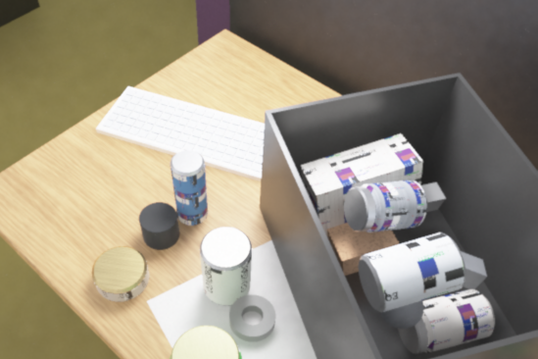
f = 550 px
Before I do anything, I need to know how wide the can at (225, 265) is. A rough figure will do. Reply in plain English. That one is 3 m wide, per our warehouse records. It looks closer to 3 inches, so I'd double-check that 3 m.
